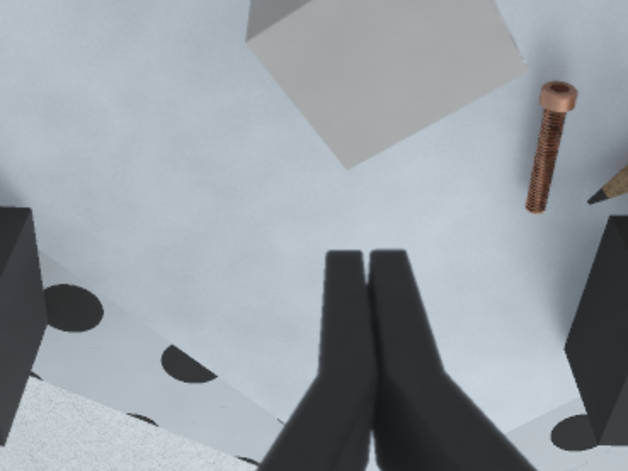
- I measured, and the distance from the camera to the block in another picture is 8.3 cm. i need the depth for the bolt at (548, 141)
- Roughly 21.9 cm.
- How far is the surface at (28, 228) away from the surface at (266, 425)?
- Roughly 12.1 cm.
